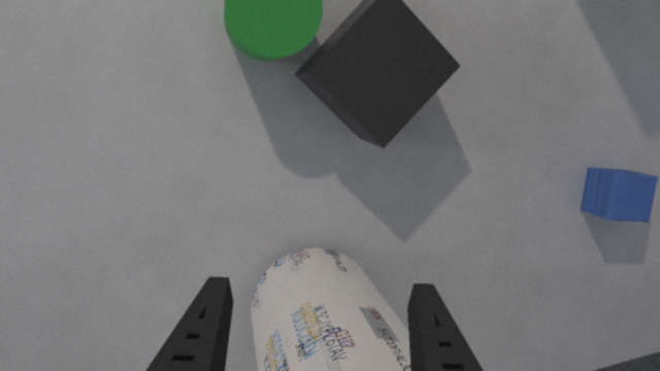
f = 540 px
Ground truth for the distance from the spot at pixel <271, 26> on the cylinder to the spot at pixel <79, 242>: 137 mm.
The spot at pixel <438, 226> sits 288 mm from the camera.
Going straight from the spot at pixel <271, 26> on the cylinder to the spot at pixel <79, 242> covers 137 mm.
